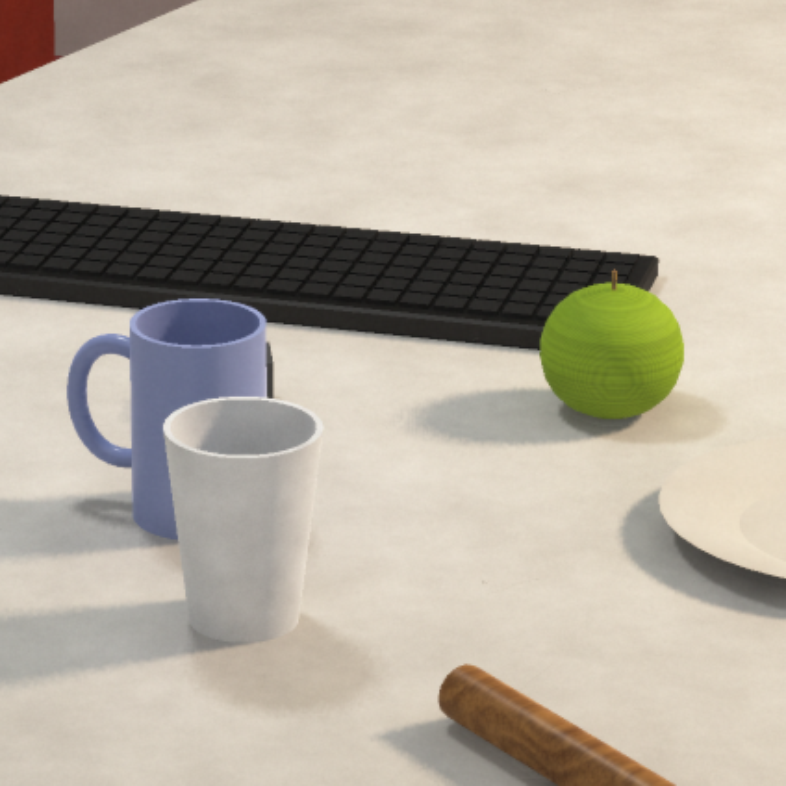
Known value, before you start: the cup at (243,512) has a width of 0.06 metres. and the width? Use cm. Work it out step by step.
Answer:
Physical span = 6.0 cm (given)
Answer: 6.0 cm
